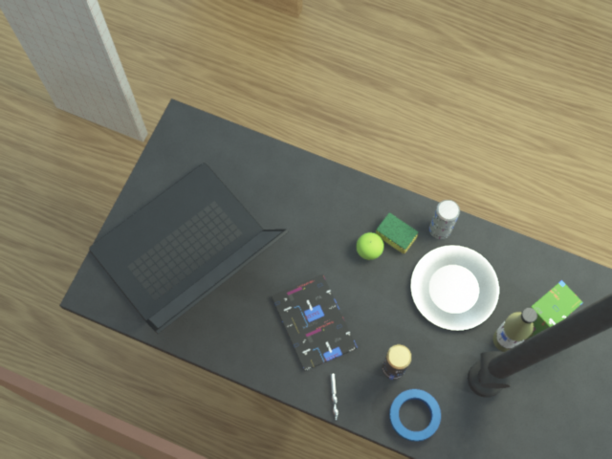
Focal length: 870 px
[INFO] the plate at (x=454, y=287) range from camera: 7 ft
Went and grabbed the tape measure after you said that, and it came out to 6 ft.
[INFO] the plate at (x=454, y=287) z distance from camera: 6 ft
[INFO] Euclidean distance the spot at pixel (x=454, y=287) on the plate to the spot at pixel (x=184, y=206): 2 ft
